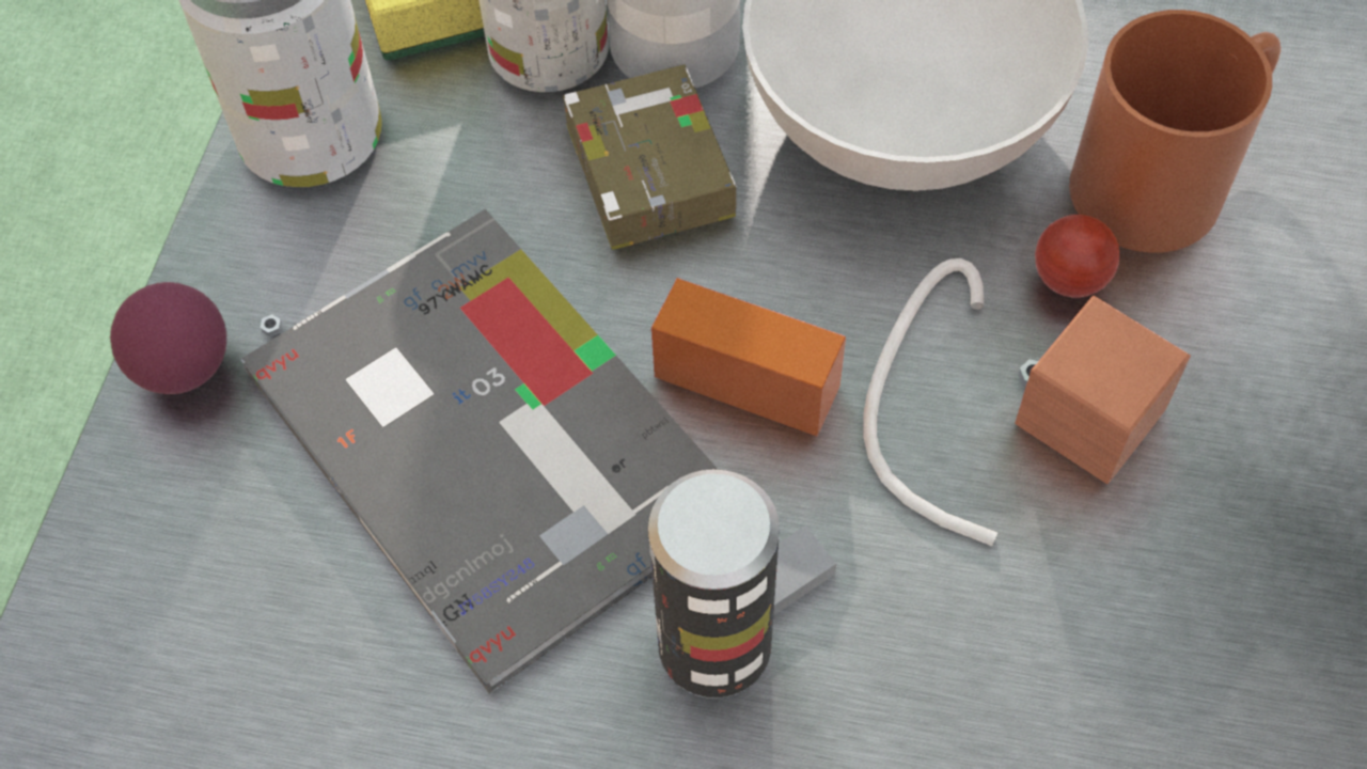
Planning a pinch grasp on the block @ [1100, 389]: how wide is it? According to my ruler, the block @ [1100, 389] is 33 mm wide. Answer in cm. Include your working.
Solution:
Real size ≈ 3.3 cm (given)
Answer: 3.3 cm
